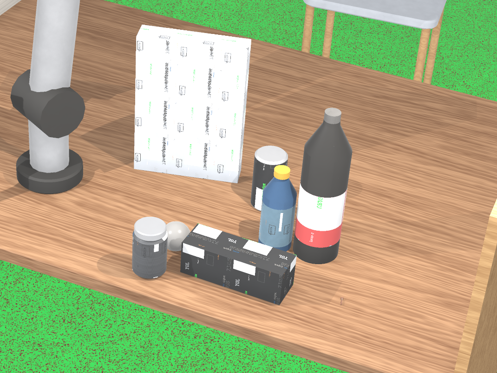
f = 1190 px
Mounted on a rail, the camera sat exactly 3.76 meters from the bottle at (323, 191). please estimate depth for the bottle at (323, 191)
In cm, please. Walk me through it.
Depth = 376.0 cm (your figure)
So the depth is 376.0 cm.
